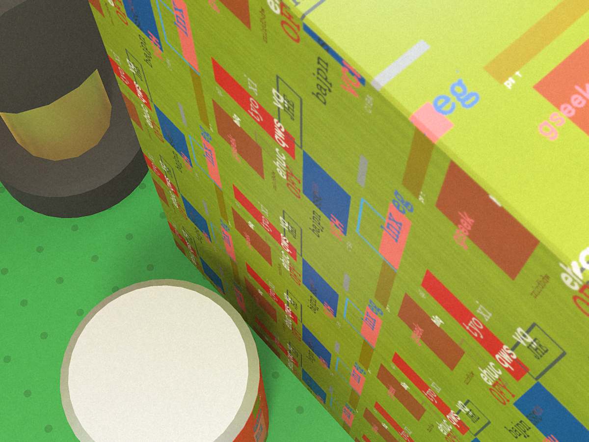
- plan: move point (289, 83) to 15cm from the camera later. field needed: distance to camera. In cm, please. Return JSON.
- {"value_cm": 18.8}
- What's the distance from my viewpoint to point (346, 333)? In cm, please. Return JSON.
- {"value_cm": 29.7}
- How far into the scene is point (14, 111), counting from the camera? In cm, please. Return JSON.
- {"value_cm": 37.2}
